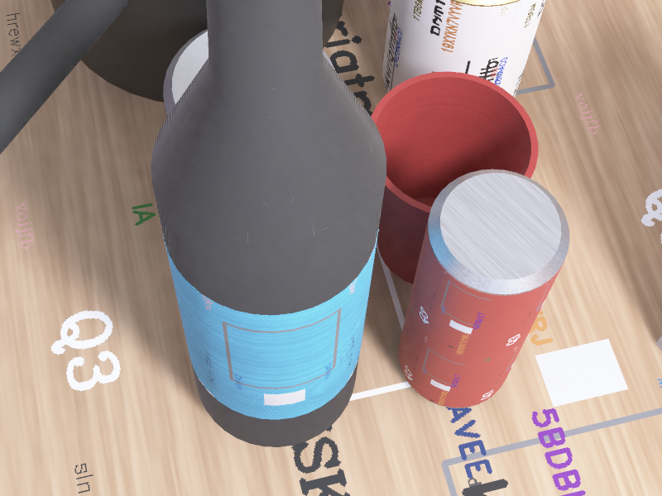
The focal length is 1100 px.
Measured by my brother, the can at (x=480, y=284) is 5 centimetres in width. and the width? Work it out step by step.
True span = 5.0 cm (from the question)
There's nothing to calculate: the width is 5.0 cm.
